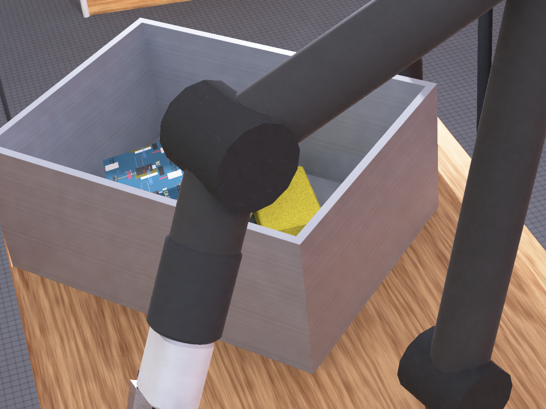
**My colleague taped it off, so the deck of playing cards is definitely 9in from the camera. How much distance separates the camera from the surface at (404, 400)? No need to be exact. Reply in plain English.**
Maybe 46in.

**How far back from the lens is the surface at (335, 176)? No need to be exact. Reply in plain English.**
Looks like 57in.

